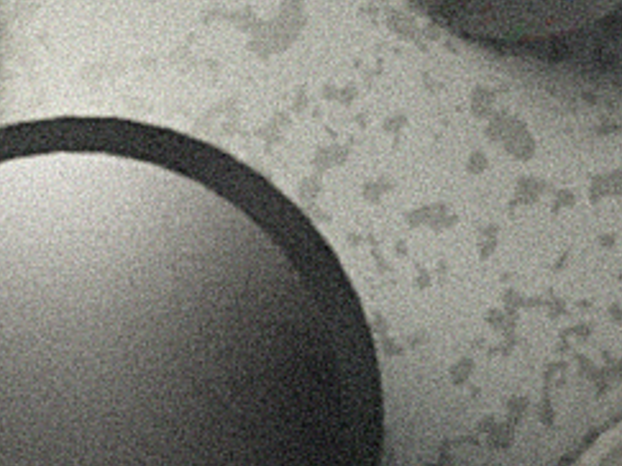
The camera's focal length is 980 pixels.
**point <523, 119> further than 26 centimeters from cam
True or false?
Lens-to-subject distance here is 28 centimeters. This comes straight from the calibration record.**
true

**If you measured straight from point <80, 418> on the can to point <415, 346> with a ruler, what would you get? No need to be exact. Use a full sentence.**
In the real scene, point <80, 418> on the can and point <415, 346> are separated by 18 centimeters, point to point.

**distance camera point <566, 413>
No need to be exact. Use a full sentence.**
Point <566, 413> is at a depth of 28 centimeters.

